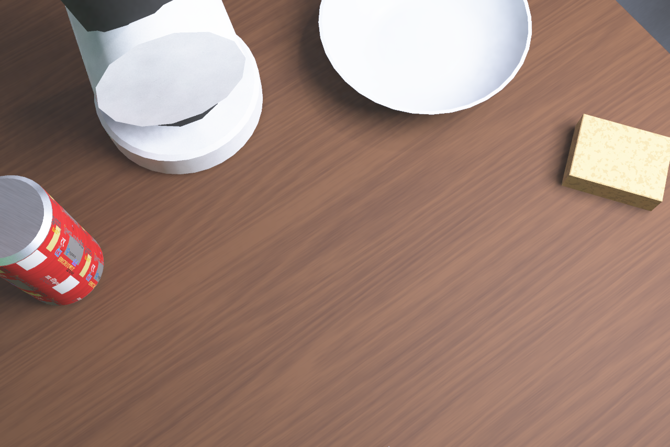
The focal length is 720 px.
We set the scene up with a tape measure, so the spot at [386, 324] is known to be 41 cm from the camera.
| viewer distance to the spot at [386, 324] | 41 cm. |
